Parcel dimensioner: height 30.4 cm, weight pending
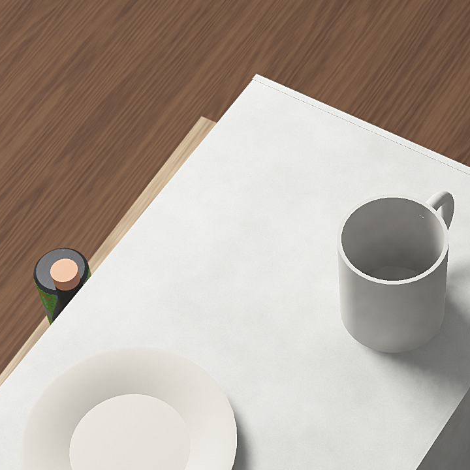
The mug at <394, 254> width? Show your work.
Distance ≈ 104.4 cm
Opposite edges: (338, 271), (446, 271)
Size in pixels = 446 - 338 = 108 px
Focal length ≈ 1470 px
True size = distance × size in pixels / focal length = 104.4 × 108 / 1470 = 7.7 cm
